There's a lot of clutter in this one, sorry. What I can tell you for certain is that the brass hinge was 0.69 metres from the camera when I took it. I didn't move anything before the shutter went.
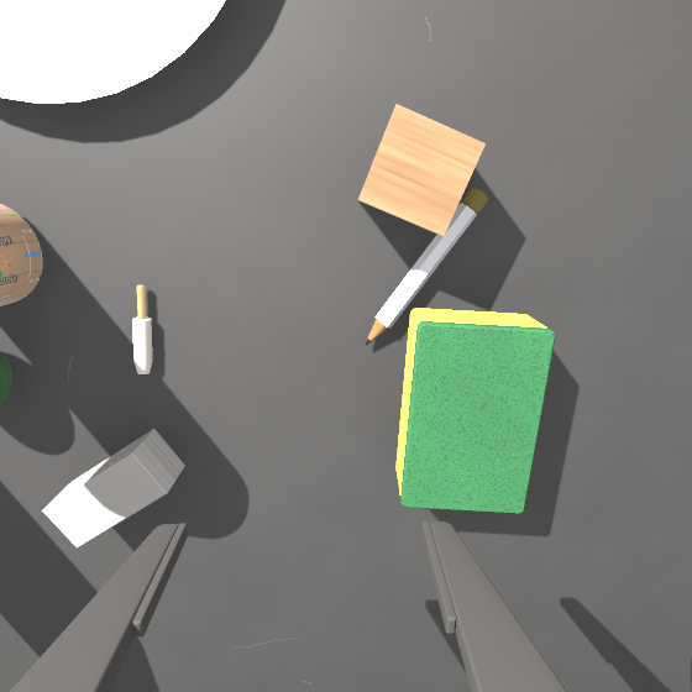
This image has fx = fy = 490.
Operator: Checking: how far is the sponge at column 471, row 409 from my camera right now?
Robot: 0.235 metres
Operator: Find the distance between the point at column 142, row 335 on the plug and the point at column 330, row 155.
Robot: 0.134 metres
